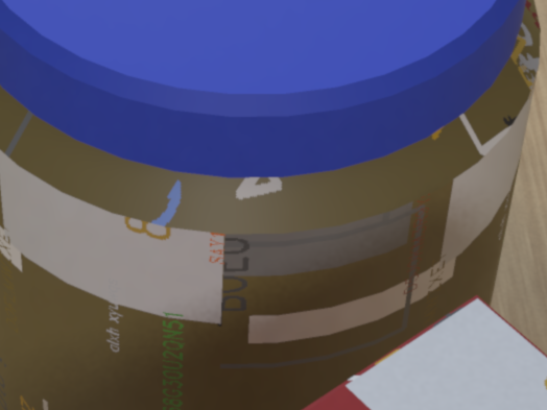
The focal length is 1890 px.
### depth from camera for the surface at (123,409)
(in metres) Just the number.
0.28

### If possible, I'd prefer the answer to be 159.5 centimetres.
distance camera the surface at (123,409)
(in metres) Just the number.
0.28

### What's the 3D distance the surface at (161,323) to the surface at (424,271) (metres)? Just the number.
0.038

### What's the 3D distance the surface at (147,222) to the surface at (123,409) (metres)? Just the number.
0.043

